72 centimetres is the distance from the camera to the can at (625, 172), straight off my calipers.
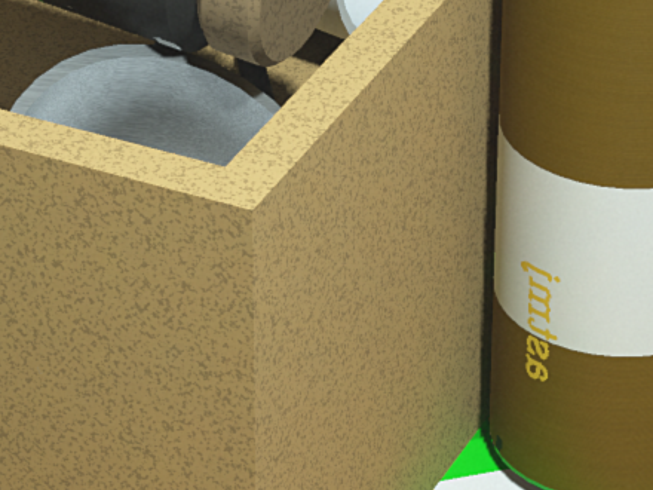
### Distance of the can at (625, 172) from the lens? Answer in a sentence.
That's given as 72 centimetres.

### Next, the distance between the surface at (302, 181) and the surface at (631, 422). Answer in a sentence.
It comes to 12.1 centimetres.

